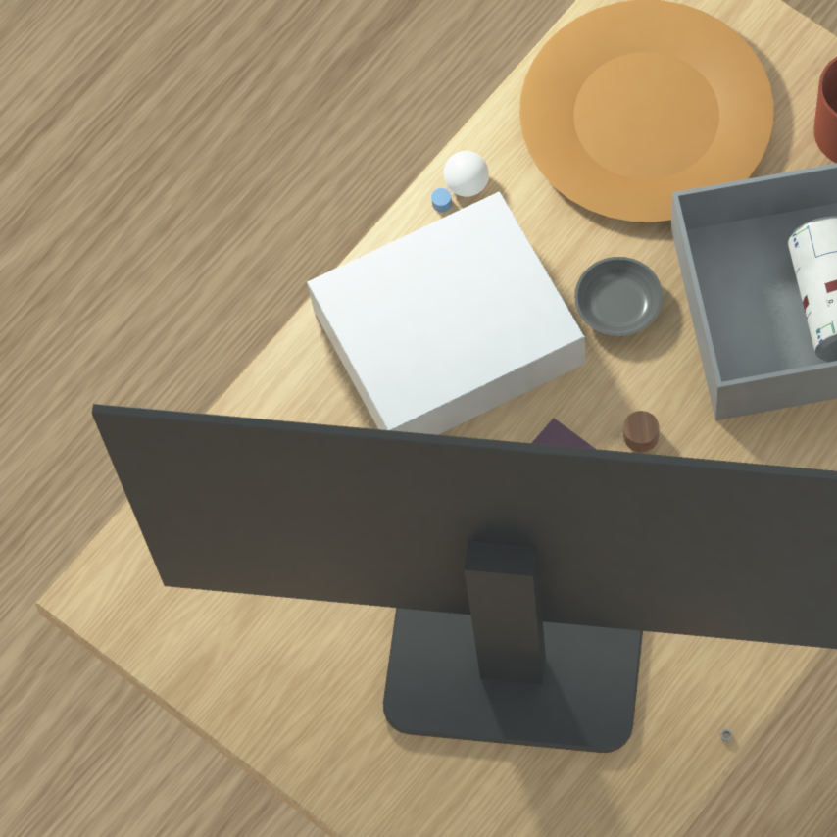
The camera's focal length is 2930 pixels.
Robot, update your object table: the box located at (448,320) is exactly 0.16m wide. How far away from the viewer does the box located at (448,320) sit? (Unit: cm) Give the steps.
True size ≈ 16.0 cm (your figure)
Opposite edges: (347, 370), (547, 273)
Size in the image = √((547 - 347)² + (370 - 273)²) = 222 px
Depth = focal length · true size / size in the image = 2930 · 16.0 / 222 = 211.2 cm
